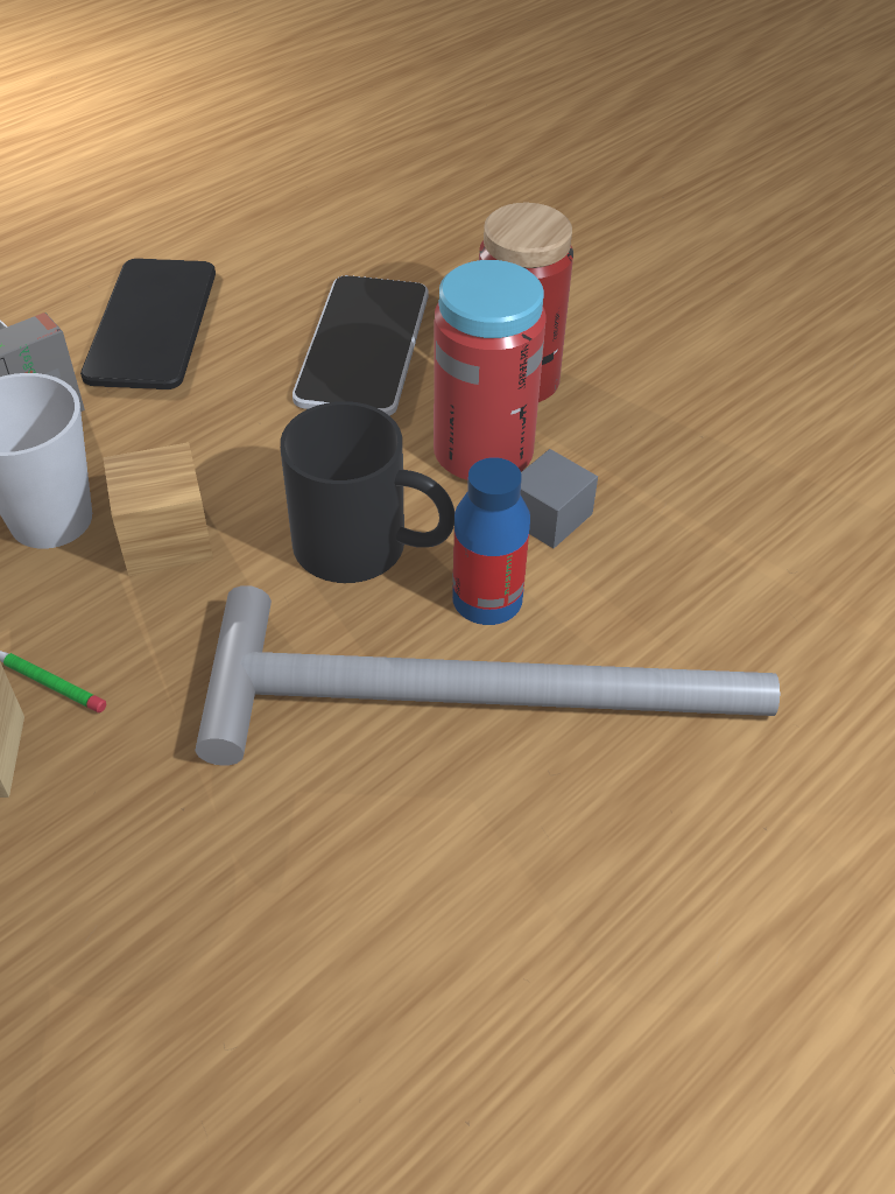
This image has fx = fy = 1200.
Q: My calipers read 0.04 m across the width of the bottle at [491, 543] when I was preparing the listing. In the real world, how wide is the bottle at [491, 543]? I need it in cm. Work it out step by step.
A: Real span = 4.0 cm, as given
Answer: 4.0 cm
